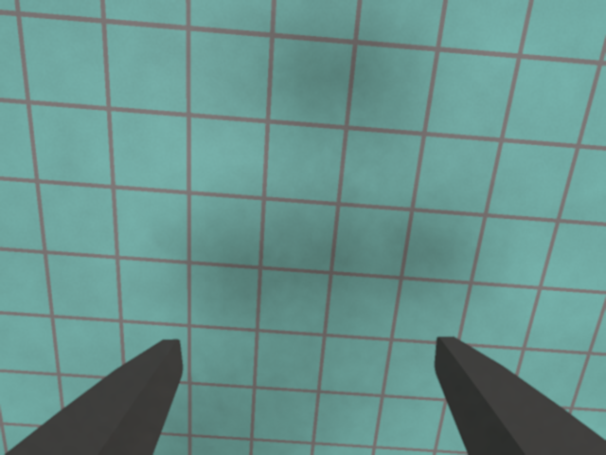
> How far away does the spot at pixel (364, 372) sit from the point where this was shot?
23.3 cm.
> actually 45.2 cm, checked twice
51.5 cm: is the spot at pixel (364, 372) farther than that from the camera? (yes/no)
No.
